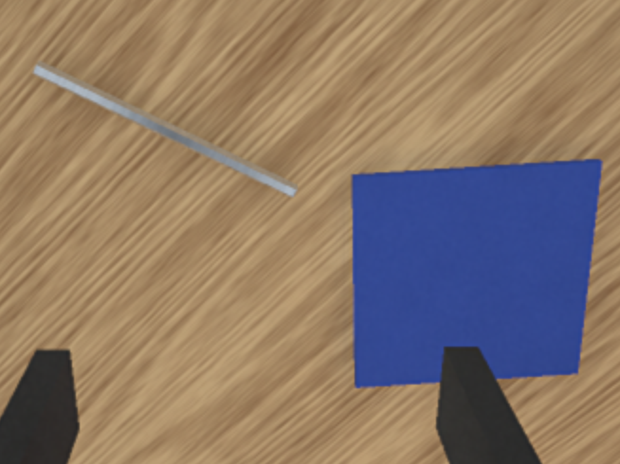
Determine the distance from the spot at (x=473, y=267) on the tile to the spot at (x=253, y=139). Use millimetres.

75 millimeters

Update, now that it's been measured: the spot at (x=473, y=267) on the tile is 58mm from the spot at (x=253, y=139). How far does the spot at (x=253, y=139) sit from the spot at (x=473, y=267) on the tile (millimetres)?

58 millimeters

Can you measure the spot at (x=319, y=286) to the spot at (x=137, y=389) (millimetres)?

51 millimeters

